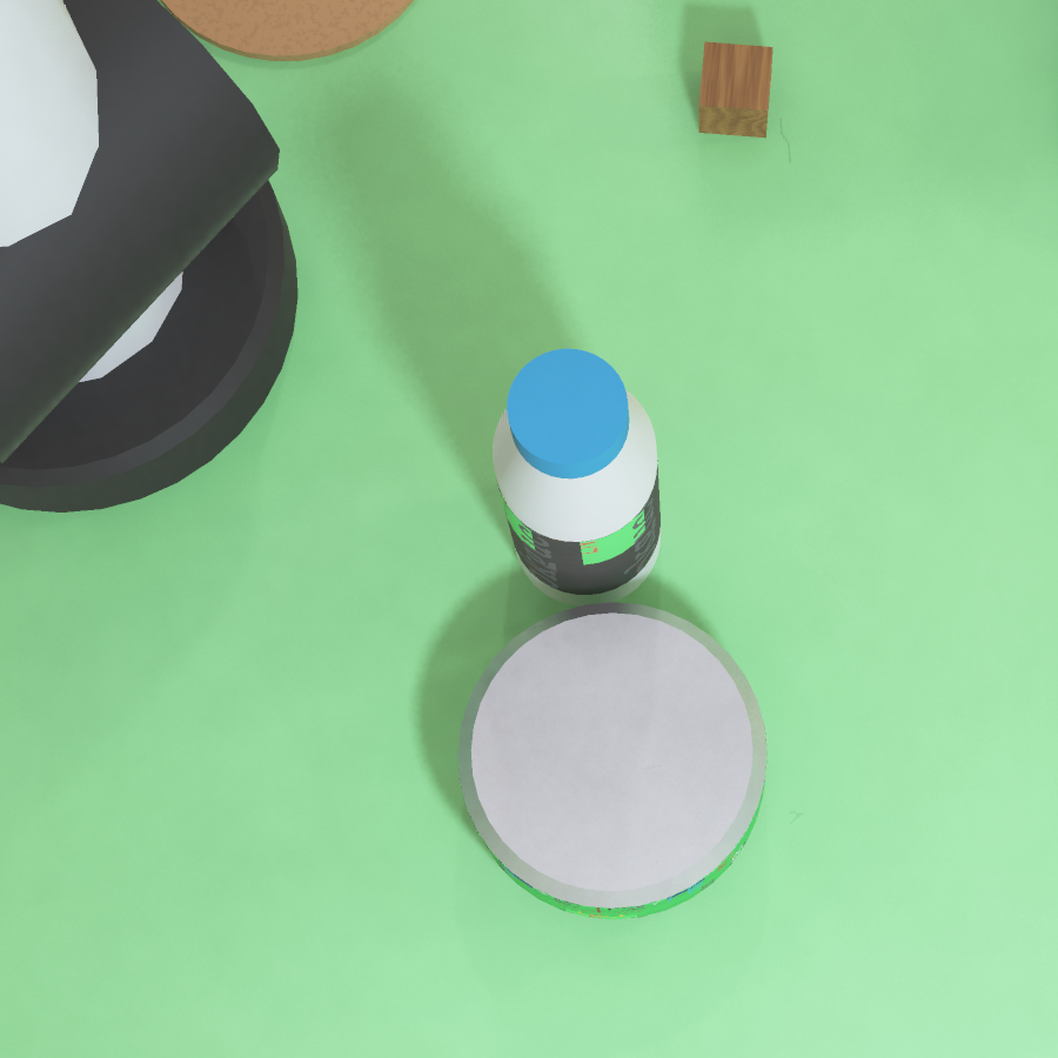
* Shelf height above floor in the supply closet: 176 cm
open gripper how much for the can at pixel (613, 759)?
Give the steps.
Distance ≈ 73.0 cm
Edges: (475, 825), (754, 694)
Apparent span = √((754 - 475)² + (825 - 694)²) = 308 px
Focal length ≈ 2670 px
Real span = distance × apparent span / focal length = 73.0 × 308 / 2670 = 8.4 cm
